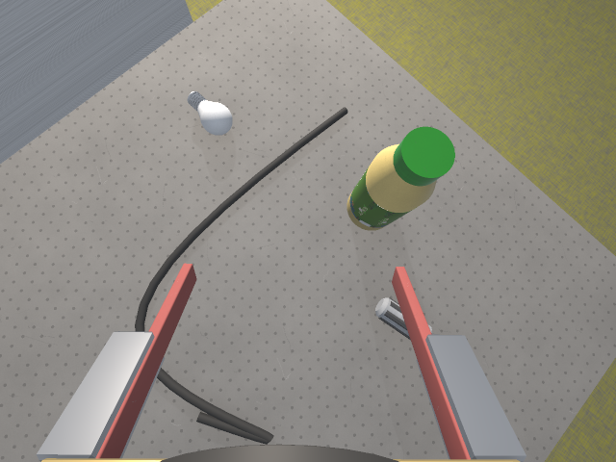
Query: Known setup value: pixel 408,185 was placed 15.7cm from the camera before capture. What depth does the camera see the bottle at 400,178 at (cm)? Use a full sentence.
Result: The bottle at 400,178 has a depth from the camera of 15.6cm.
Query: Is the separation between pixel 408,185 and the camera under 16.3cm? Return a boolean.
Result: True
